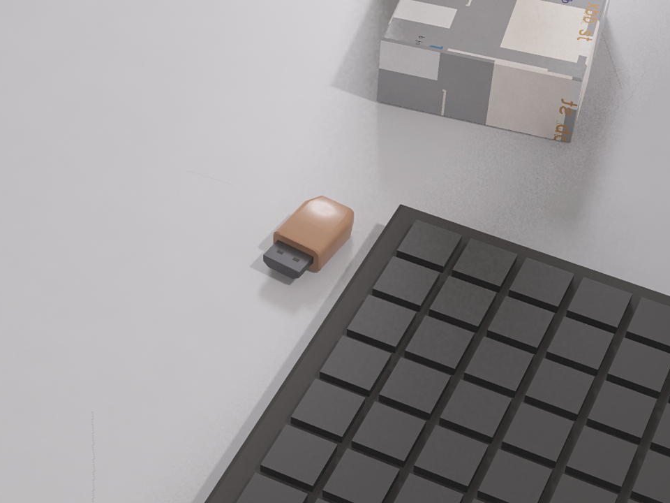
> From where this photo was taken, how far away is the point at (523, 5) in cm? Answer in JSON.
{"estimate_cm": 54.9}
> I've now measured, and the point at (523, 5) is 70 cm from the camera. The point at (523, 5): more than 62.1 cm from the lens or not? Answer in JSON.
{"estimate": true}
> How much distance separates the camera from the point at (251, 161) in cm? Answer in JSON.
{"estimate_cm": 67}
